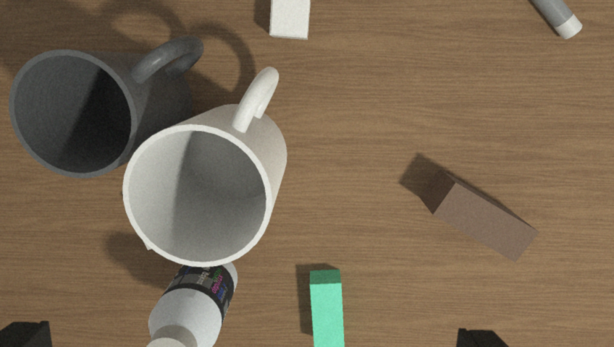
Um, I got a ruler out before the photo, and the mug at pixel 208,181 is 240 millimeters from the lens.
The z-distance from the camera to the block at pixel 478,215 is 214 millimeters.
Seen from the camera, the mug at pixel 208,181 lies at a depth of 240 millimeters.
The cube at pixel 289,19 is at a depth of 201 millimeters.
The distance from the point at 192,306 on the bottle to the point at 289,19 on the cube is 149 millimeters.
